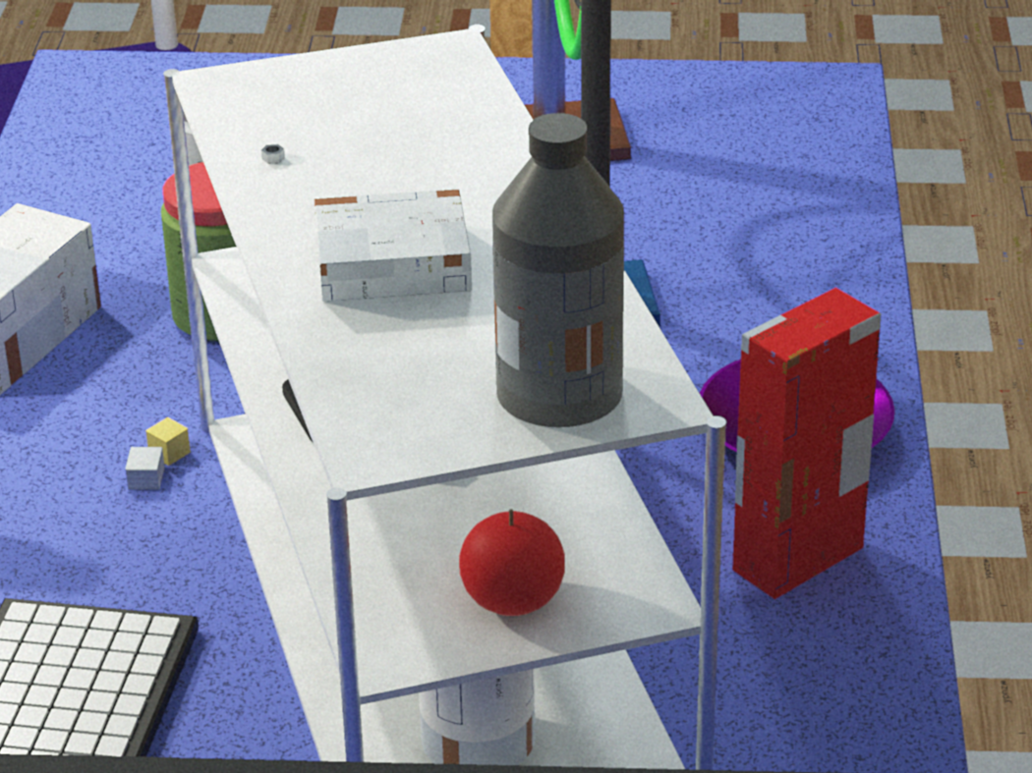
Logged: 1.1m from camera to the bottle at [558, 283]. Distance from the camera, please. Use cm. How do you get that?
Distance from the camera = 110.0 cm, as given
So the depth is 110.0 cm.
